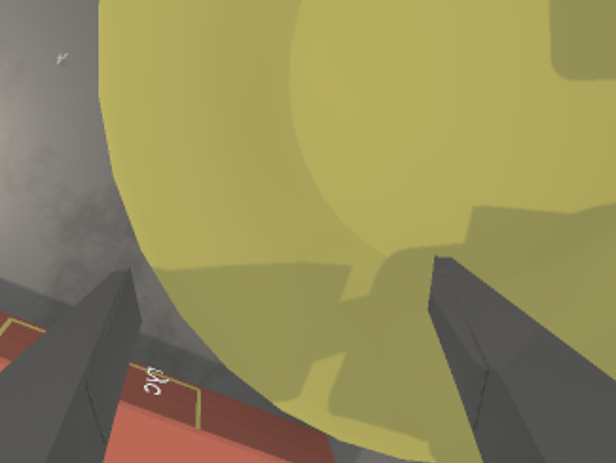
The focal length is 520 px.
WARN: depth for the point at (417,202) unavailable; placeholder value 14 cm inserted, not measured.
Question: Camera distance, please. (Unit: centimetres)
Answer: ~14.7 cm

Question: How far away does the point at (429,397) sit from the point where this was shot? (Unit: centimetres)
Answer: ~14.9 cm

